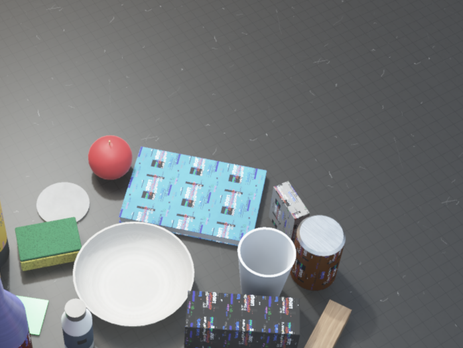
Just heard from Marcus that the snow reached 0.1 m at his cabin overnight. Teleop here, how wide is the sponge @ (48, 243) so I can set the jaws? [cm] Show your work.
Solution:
Depth ≈ 160.4 cm
Opposite edges: (18, 249), (79, 238)
Apparent span = √((79 − 18)² + (249 − 238)²) = 62 px
Focal length ≈ 1020 px
True span = depth × apparent span / focal length = 160.4 × 62 / 1020 = 9.7 cm
